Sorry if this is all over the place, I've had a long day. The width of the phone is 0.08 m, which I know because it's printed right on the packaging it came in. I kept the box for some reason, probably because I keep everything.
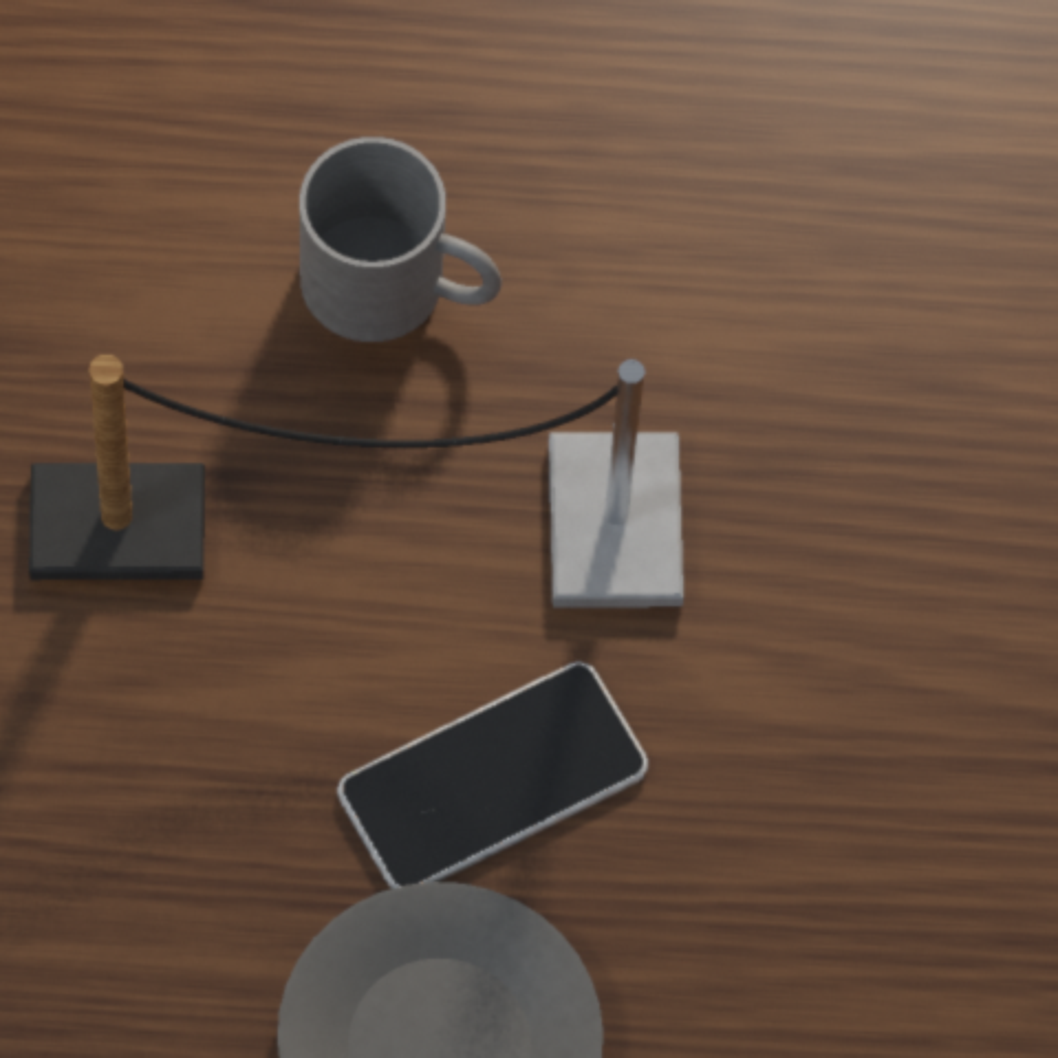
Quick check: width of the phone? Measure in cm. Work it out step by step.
True span ~ 8.0 cm (given)
No estimate is needed, so the answer is 8.0 cm.
